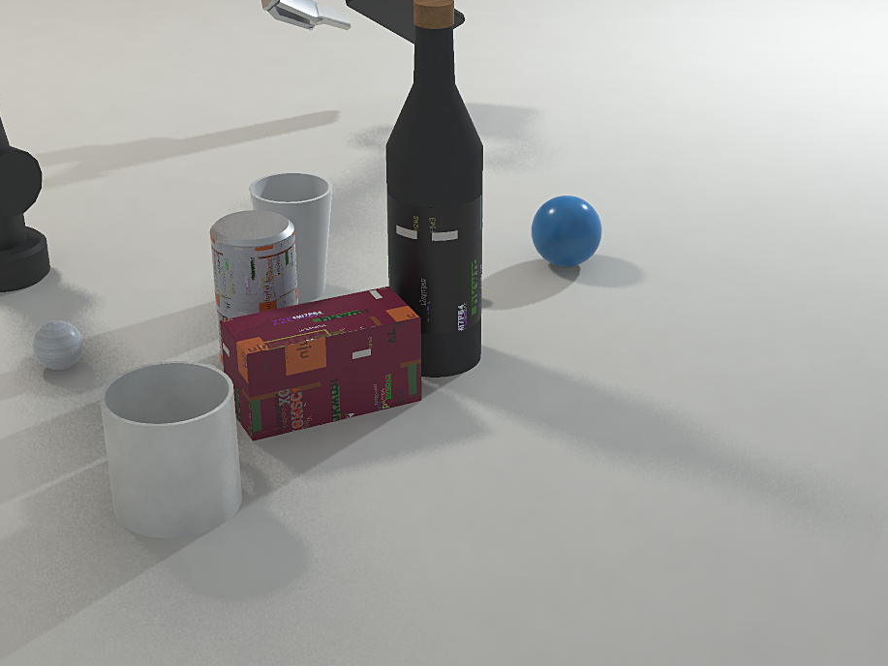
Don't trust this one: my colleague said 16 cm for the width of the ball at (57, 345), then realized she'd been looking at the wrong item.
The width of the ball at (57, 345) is 4 cm.
